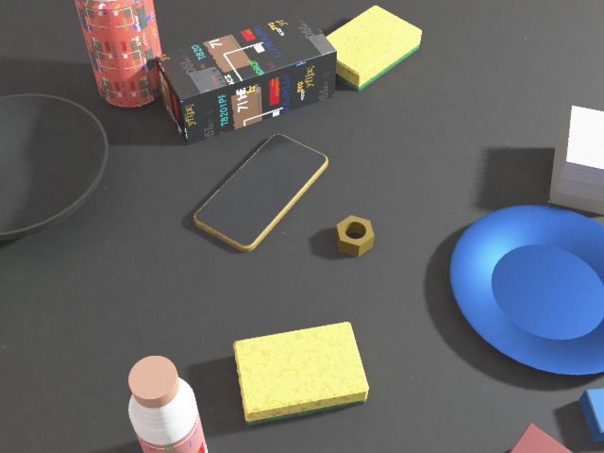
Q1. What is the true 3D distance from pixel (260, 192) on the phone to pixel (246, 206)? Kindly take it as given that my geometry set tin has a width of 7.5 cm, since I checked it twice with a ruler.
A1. 2.2 cm

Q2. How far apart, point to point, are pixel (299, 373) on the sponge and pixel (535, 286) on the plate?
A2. 23.5 cm

